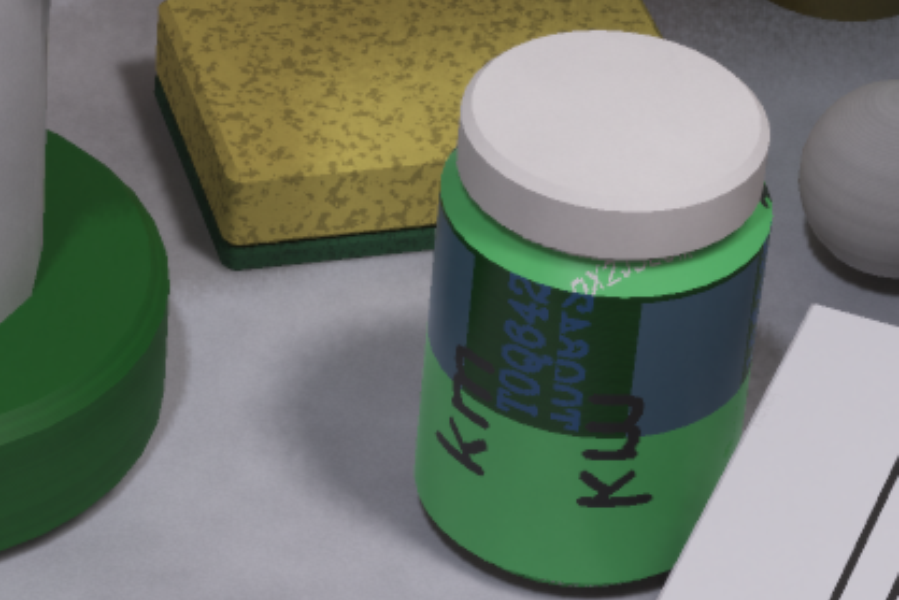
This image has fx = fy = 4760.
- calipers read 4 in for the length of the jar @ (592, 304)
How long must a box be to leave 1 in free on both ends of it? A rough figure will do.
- 6 in
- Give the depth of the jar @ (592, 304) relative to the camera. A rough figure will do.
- 33 in
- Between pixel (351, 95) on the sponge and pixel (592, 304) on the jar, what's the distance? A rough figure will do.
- 5 in
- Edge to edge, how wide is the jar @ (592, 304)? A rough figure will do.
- 2 in
